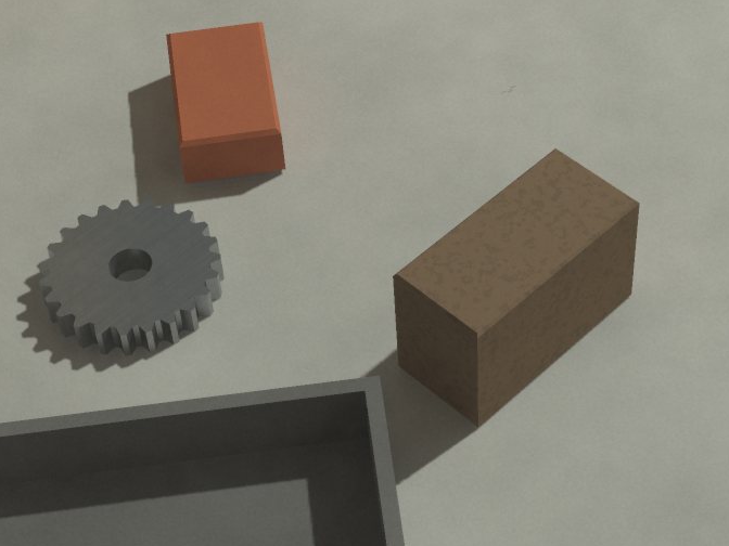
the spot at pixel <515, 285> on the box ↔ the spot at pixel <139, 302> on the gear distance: 111 millimetres
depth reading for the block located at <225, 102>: 554 millimetres
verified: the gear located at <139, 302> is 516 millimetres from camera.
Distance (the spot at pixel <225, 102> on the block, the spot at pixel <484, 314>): 129 millimetres
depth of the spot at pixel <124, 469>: 487 millimetres
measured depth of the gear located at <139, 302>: 516 millimetres
